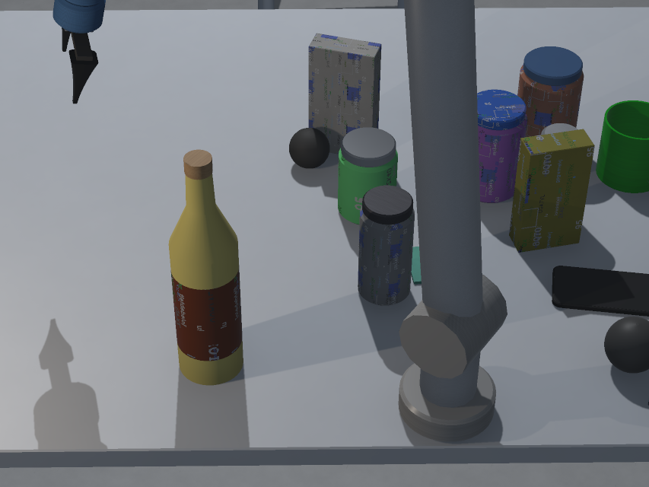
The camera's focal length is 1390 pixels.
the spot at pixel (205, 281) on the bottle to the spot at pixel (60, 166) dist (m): 0.51
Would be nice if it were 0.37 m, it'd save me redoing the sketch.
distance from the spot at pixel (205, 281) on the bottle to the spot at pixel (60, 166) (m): 0.51
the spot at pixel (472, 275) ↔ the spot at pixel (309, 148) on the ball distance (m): 0.52
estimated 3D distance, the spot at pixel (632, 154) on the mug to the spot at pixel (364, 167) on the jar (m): 0.37
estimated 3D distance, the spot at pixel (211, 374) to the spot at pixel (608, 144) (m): 0.65
